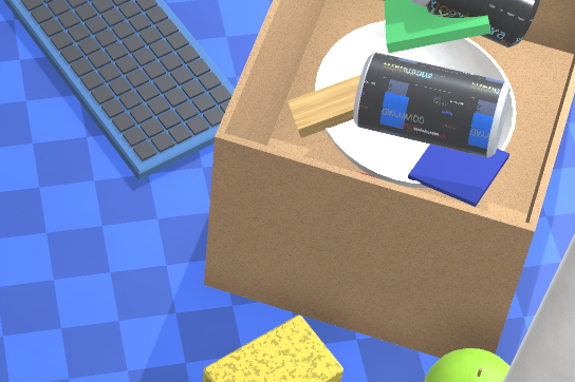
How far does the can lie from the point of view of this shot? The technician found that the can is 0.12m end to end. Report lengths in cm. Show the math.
True size ≈ 12.0 cm (your figure)
Edge pixels: (357, 87), (503, 121)
Size in the image = √((503 − 357)² + (121 − 87)²) = 150 px
Focal length ≈ 1890 px
Depth = focal length × true size ÷ size in the image = 1890 × 12.0 ÷ 150 = 151.2 cm
